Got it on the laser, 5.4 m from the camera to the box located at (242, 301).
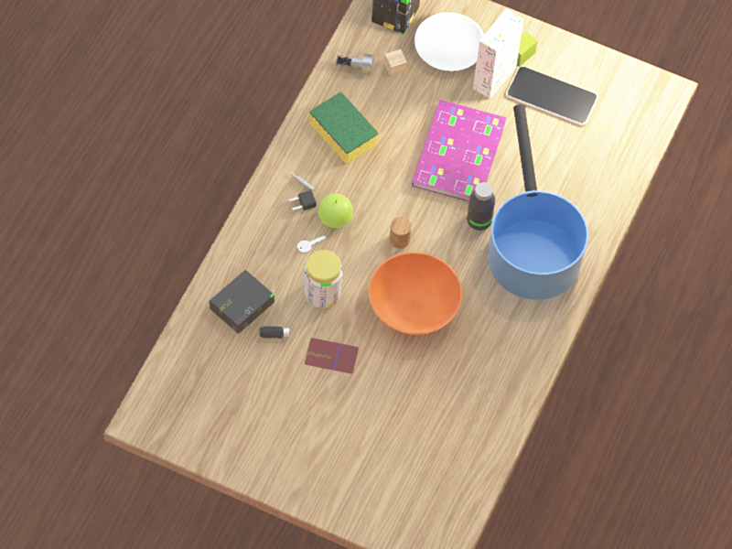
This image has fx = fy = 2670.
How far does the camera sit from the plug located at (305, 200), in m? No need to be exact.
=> 5.5 m
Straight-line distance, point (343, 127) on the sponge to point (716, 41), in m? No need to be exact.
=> 1.6 m
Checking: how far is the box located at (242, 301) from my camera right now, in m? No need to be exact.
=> 5.4 m
